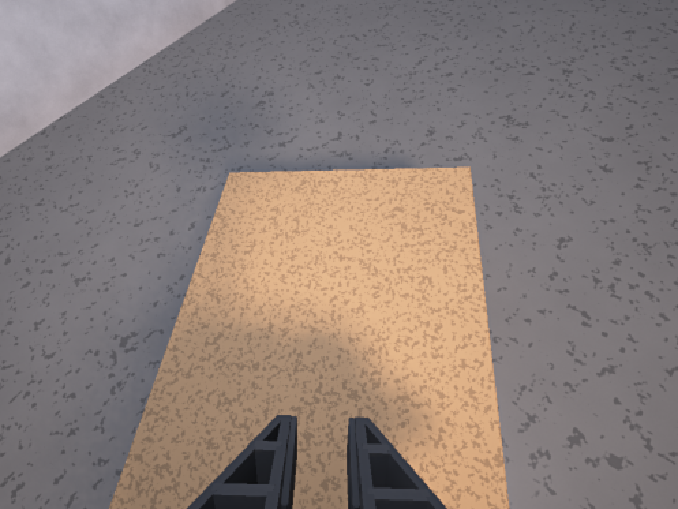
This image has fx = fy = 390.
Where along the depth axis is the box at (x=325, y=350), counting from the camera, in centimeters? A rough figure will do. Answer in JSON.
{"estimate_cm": 18}
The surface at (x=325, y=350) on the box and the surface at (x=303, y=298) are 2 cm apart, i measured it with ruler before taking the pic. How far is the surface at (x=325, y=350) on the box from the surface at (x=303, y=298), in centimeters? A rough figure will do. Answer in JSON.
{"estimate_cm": 2}
